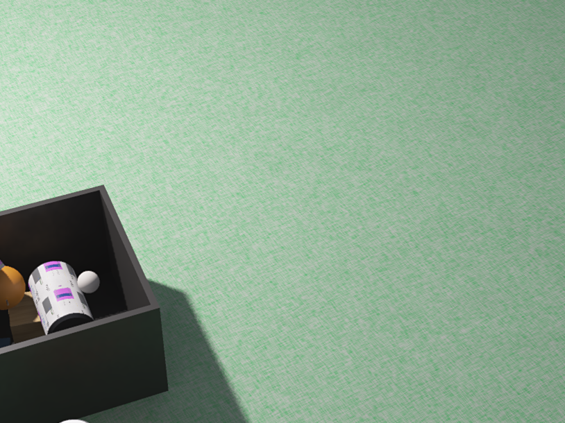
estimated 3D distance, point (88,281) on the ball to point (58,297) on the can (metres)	0.05
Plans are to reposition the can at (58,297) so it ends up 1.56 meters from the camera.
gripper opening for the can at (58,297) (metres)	0.06
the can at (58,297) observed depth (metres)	1.55
